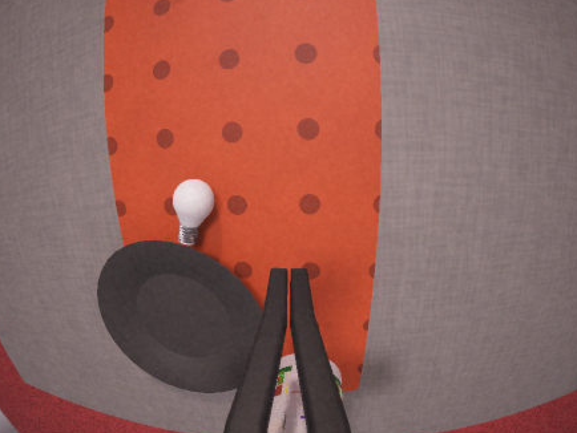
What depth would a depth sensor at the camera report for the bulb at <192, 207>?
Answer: 19 cm.
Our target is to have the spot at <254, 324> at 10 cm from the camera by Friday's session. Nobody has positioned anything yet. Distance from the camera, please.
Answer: 22 cm.
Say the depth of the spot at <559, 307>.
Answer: 22 cm.
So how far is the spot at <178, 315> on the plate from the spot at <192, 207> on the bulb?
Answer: 11 cm.
